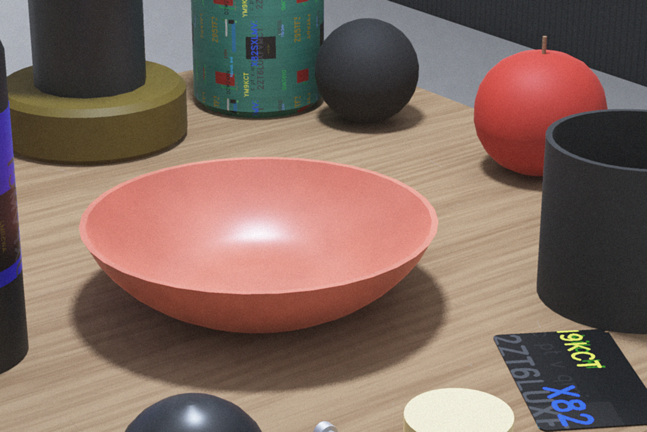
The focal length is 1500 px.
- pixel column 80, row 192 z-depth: 851 mm
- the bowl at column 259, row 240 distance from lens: 768 mm
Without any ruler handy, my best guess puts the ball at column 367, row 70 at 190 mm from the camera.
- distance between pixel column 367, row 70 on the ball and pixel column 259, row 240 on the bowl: 197 mm
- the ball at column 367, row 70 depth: 925 mm
